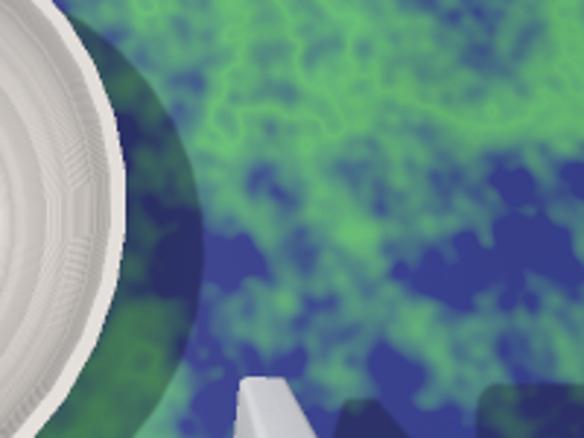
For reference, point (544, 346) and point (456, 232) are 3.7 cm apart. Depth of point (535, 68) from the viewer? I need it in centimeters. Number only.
30.8
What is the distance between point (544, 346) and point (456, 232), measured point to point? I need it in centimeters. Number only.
3.7
